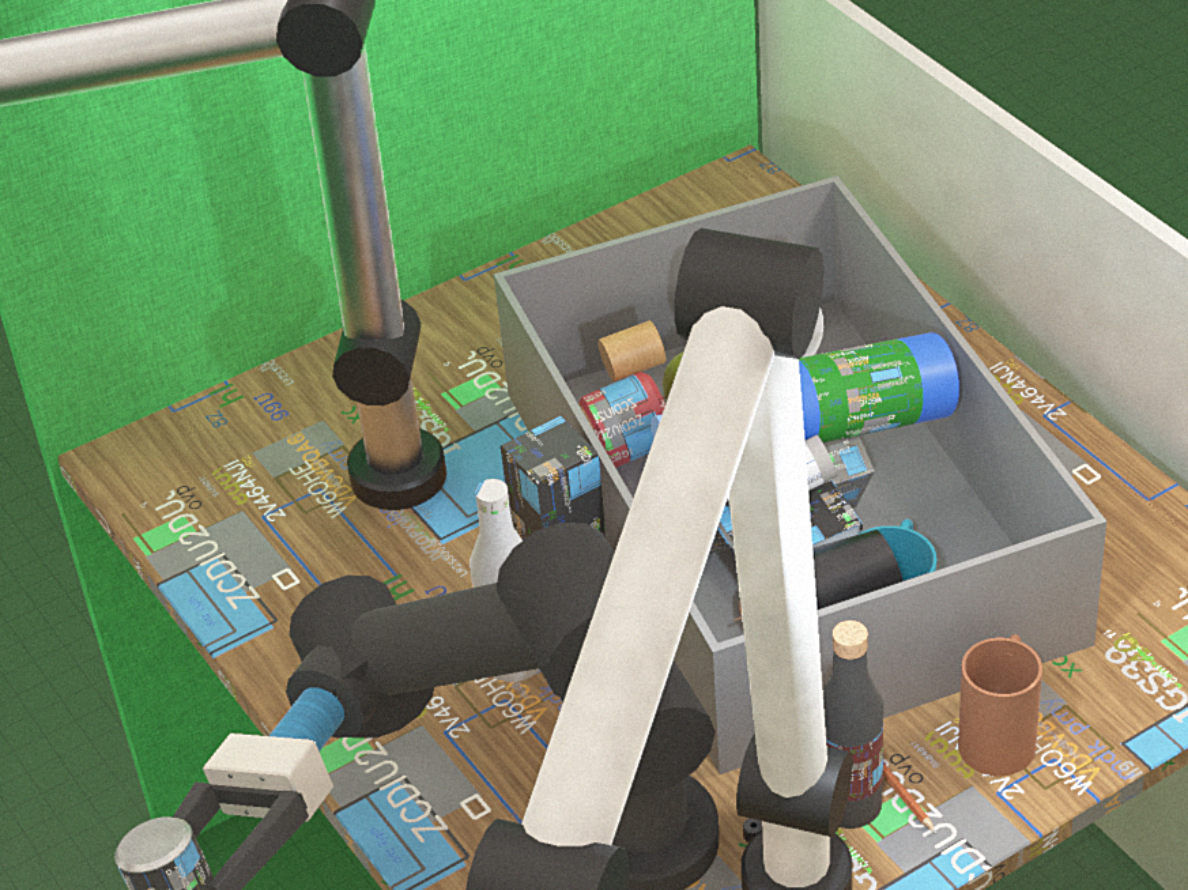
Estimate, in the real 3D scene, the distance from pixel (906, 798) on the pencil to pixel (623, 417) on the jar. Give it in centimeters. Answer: About 53 centimeters.
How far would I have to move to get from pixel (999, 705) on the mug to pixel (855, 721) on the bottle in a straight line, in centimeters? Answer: About 15 centimeters.
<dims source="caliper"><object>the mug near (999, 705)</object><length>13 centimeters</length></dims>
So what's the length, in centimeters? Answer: 13 centimeters.
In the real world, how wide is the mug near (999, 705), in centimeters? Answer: About 7 centimeters.
